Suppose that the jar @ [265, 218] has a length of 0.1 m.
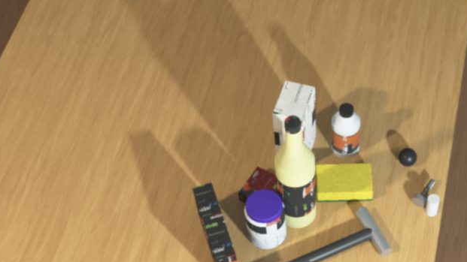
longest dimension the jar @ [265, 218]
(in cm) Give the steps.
Real span = 10.0 cm (given)
No estimate is needed, so the answer is 10.0 cm.
